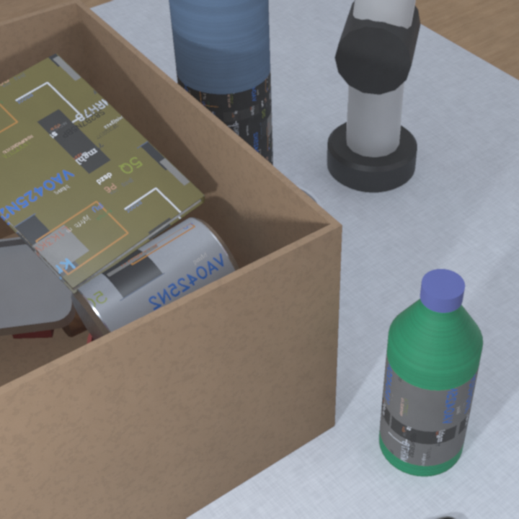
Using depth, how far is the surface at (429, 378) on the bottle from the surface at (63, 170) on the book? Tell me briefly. About 31.6 cm apart.
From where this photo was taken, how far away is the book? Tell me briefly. Somewhere near 71.3 cm.
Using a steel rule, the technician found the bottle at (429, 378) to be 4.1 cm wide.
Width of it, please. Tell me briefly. 4.1 cm, going by the figure you gave.
